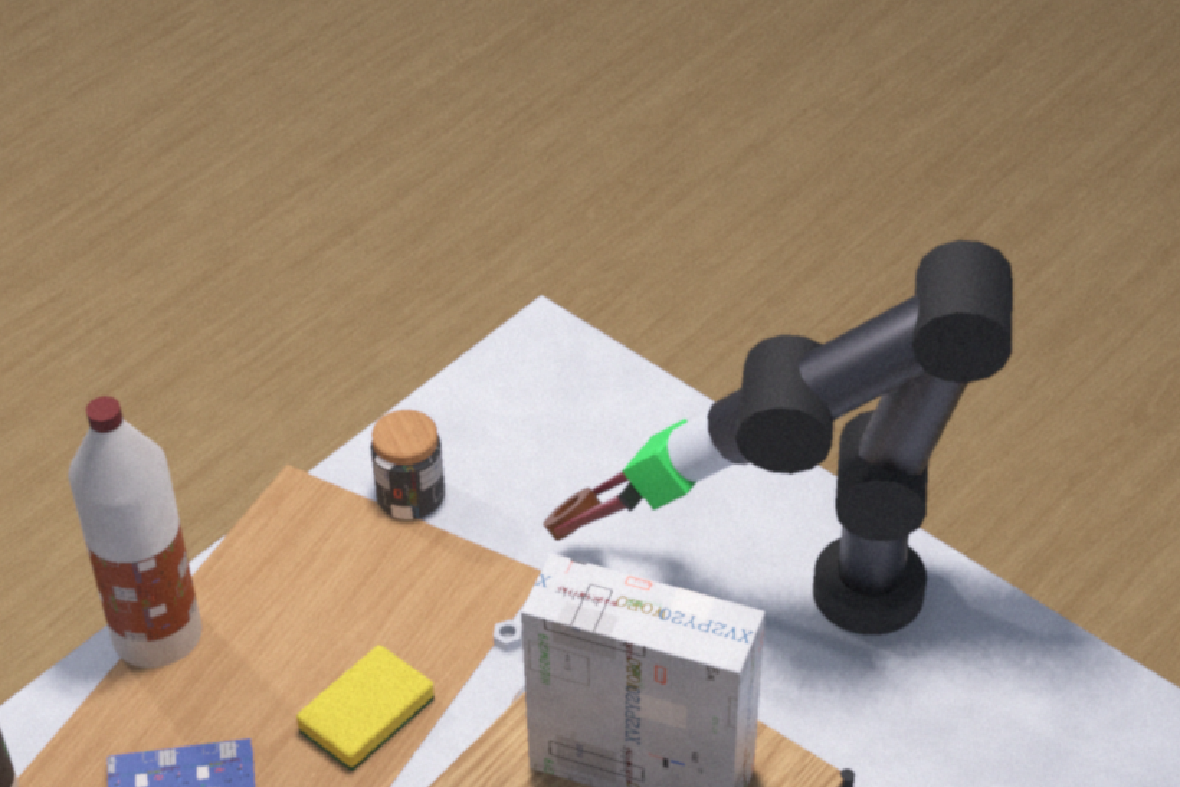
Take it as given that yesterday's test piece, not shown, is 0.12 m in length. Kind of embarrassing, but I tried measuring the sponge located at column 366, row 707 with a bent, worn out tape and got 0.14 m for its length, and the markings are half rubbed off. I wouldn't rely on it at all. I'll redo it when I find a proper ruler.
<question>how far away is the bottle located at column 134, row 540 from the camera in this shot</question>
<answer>Roughly 2.1 m</answer>
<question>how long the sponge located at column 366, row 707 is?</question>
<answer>Roughly 0.12 m</answer>
